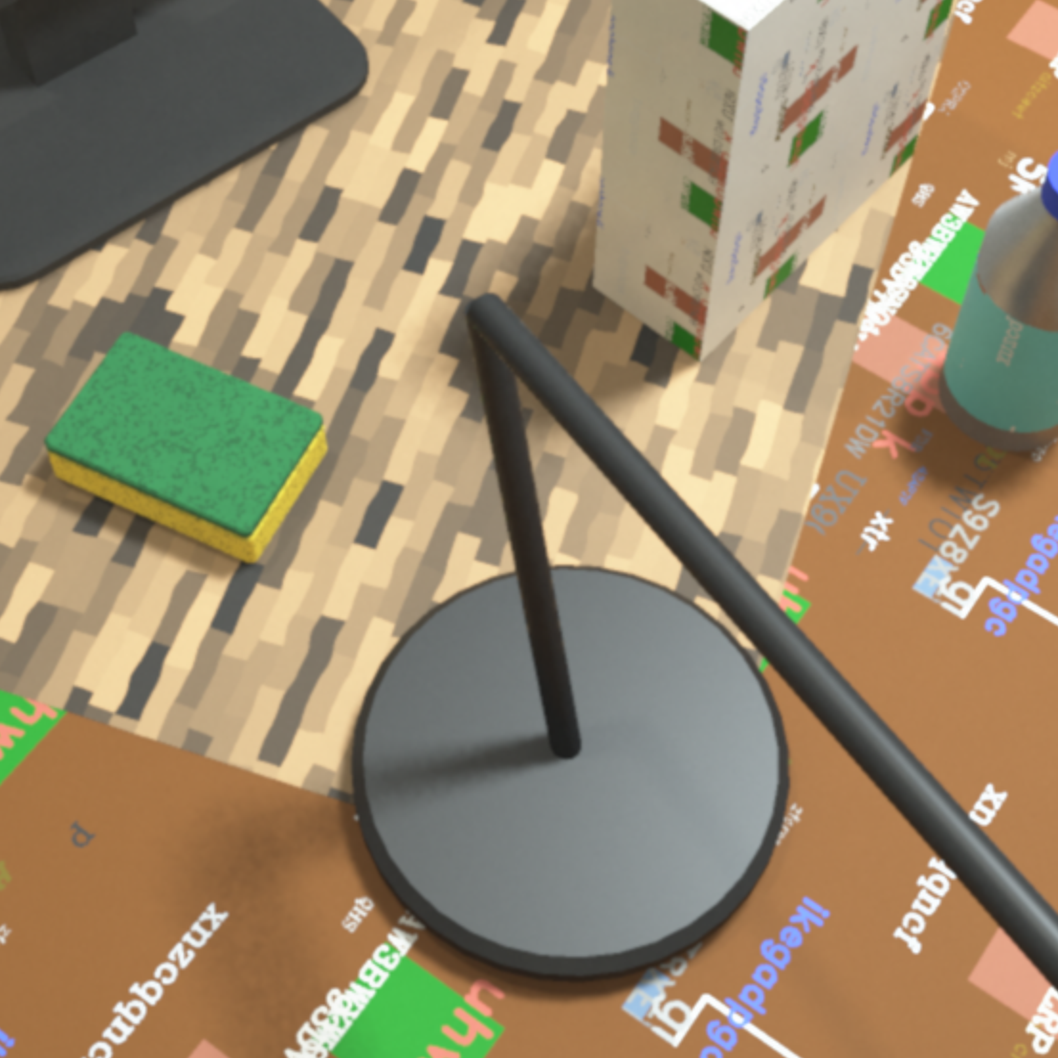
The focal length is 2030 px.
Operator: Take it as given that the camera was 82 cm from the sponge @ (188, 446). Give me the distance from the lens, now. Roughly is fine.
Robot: 82 cm
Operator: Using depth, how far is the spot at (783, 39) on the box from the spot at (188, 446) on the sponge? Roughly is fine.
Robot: about 29 cm
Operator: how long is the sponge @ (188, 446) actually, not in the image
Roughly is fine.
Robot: about 10 cm
